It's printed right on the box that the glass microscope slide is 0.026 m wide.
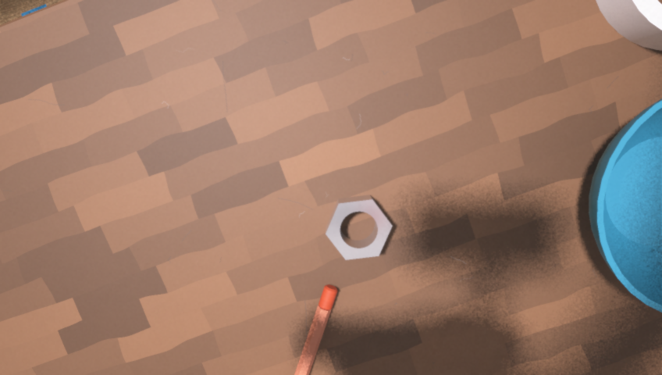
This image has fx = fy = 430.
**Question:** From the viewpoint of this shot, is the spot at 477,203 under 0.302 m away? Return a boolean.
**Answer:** True

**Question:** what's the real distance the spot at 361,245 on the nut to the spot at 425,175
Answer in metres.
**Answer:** 0.055 m

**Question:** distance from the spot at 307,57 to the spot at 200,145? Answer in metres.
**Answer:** 0.079 m

